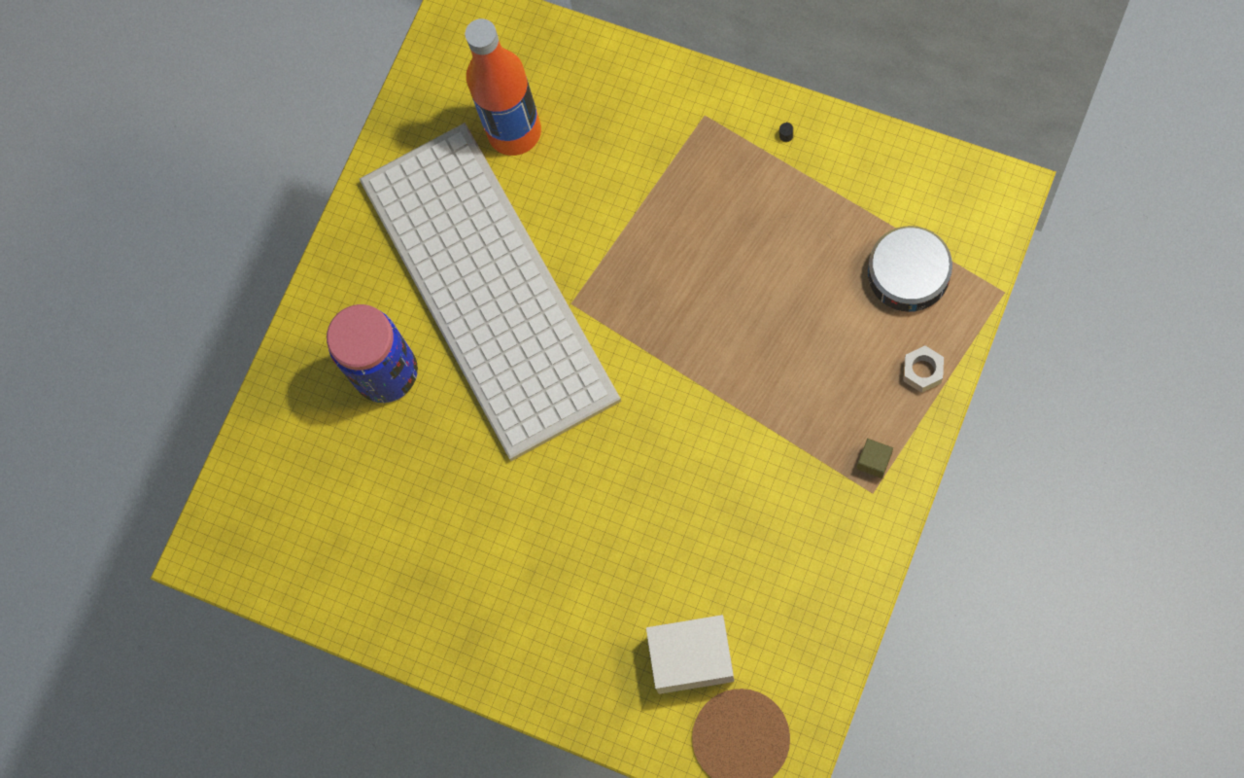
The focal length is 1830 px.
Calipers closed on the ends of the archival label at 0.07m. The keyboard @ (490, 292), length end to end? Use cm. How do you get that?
Depth ~ 192.6 cm
Edge pixels: (413, 150), (566, 431)
Size in pixels = sqrt((566 - 413)**2 + (431 - 150)**2) = 320 px
Actual size = depth * size in pixels / focal length = 192.6 * 320 / 1830 = 33.7 cm
